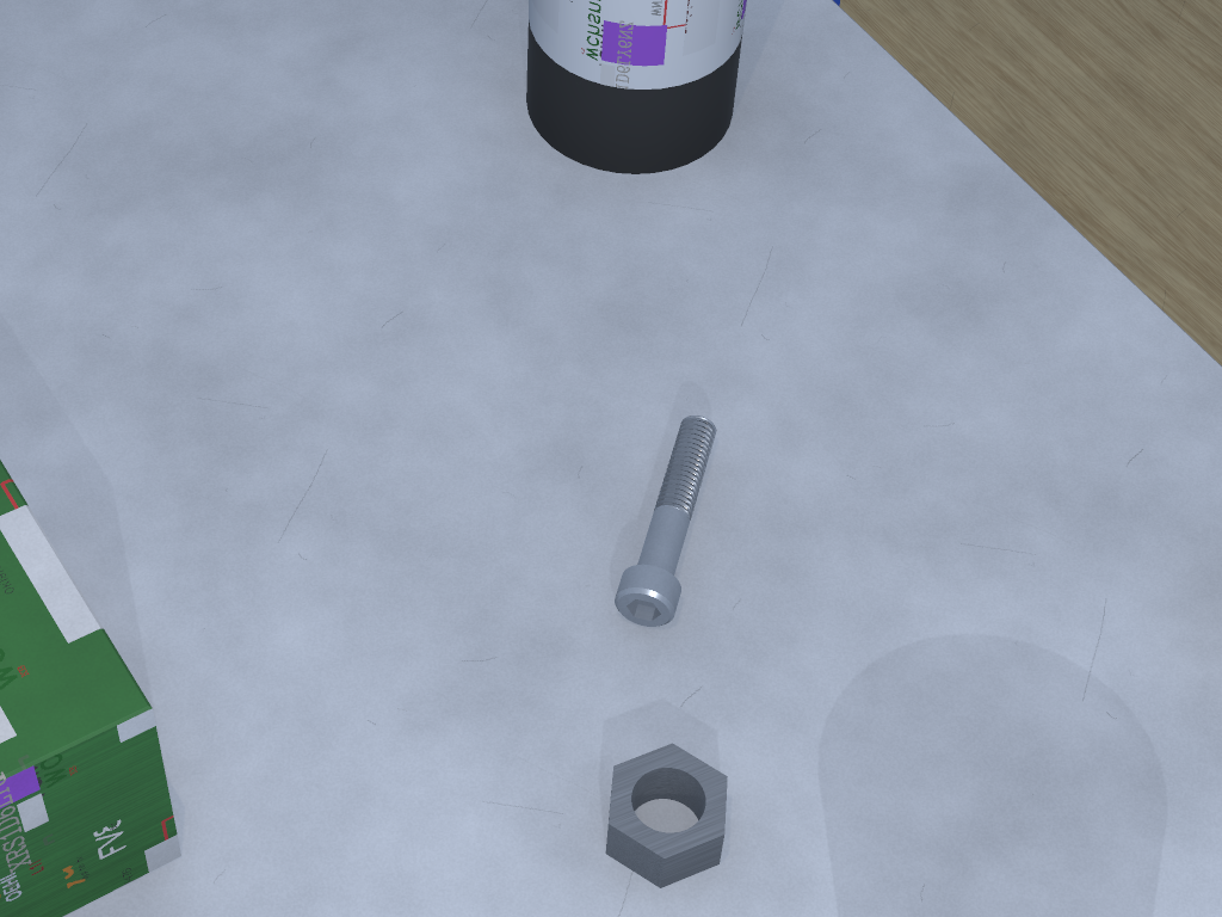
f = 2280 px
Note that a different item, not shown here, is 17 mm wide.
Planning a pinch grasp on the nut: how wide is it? roughly 32 mm
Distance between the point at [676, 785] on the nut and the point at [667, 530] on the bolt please 85 mm or so.
